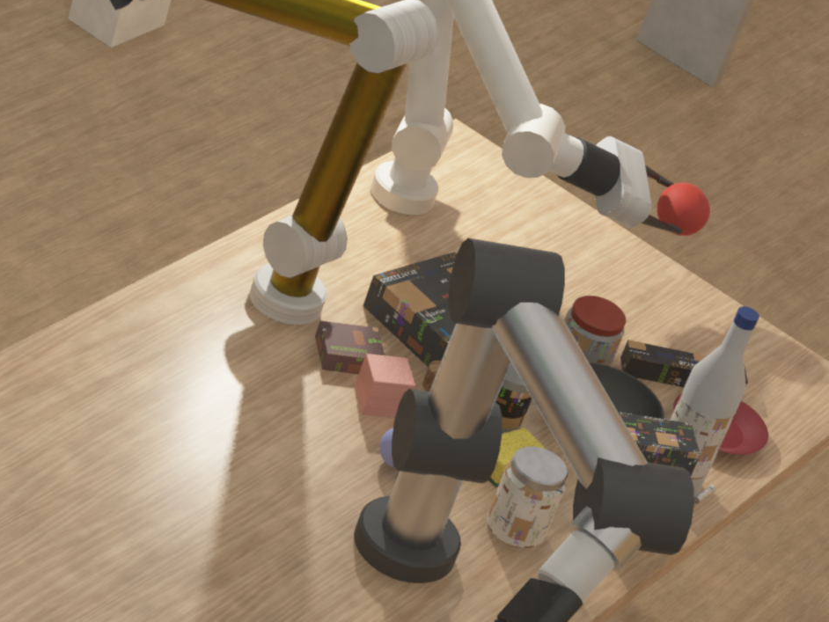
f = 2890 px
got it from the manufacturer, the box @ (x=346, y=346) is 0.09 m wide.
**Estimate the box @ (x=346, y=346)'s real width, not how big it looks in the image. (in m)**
0.09 m.

